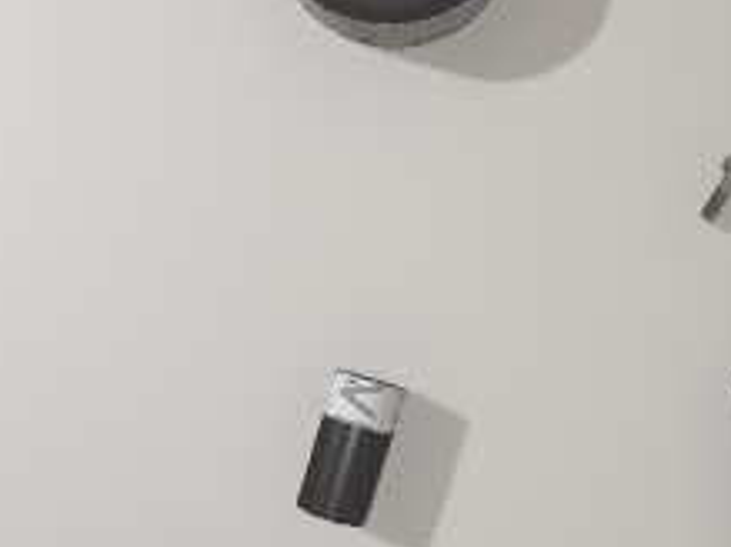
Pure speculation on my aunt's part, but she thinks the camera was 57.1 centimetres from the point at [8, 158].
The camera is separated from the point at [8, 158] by 33.7 centimetres.
